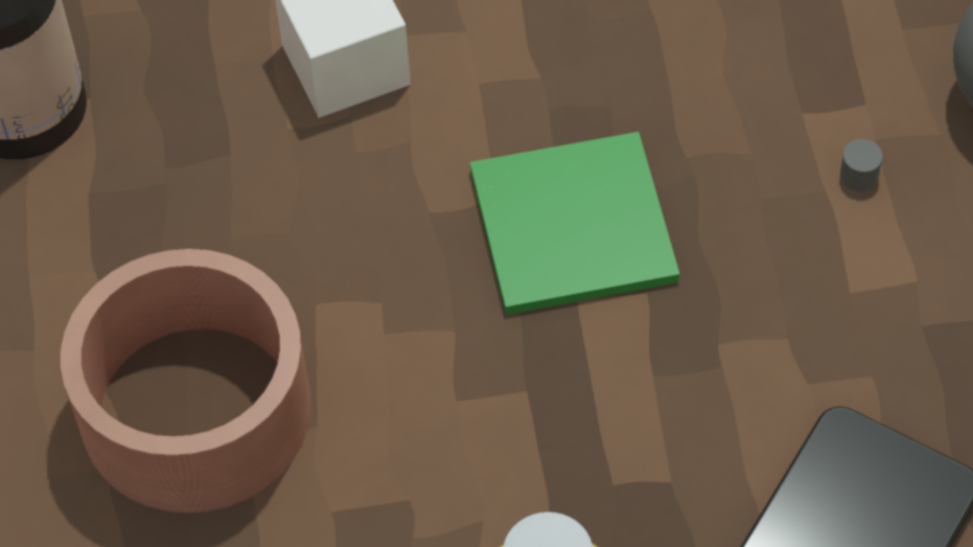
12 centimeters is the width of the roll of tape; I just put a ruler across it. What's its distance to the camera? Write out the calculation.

Physical span = 12.0 cm (from the question)
Endpoints: (72, 406), (304, 355)
Span in the image = sqrt((304 - 72)**2 + (406 - 355)**2) = 238 px
Focal length ~ 2570 px
Depth = focal length * physical span / span in the image = 2570 * 12.0 / 238 = 129.6 cm
